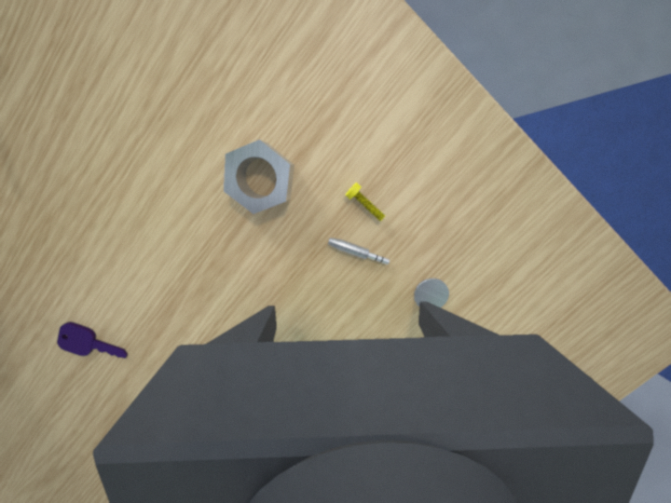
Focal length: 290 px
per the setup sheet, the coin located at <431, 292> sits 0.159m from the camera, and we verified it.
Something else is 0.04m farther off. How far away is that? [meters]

0.199m

